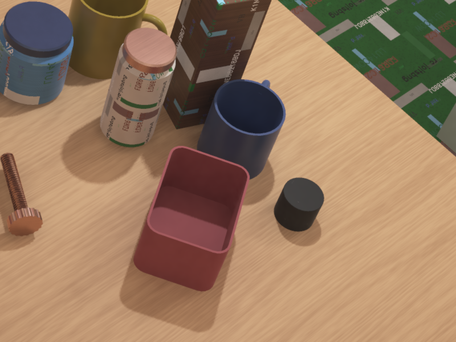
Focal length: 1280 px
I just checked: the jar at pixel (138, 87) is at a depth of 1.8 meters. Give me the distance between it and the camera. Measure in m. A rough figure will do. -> 1.8 meters
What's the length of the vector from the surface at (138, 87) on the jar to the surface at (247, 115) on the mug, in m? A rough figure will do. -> 0.2 meters
